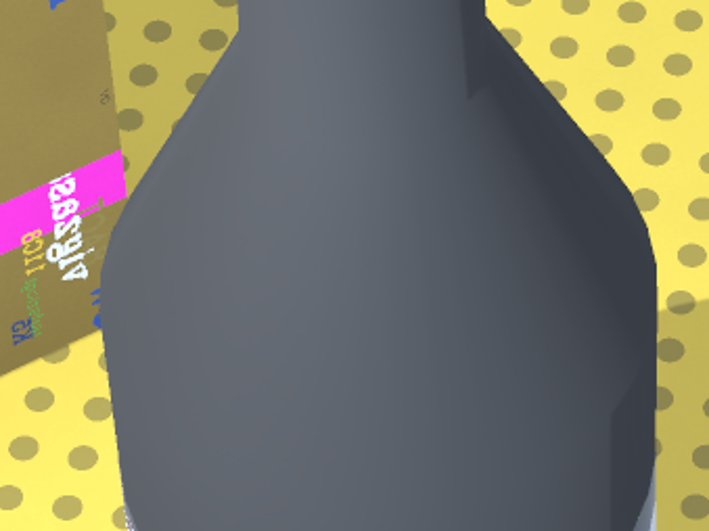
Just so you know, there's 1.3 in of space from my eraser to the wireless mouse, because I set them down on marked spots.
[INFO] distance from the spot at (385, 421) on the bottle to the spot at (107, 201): 9.4 in
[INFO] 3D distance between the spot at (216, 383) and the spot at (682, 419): 9.8 in
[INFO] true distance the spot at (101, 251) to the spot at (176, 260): 9.3 in
